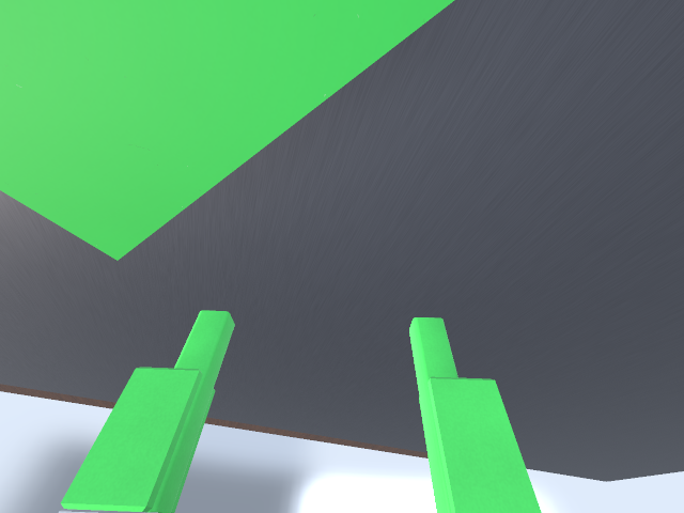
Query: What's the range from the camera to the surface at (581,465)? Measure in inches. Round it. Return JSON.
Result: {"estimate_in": 21}
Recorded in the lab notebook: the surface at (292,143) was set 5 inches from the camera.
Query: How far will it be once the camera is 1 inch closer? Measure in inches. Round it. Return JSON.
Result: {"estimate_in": 4}
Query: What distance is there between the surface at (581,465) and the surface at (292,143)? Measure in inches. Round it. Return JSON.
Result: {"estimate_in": 28}
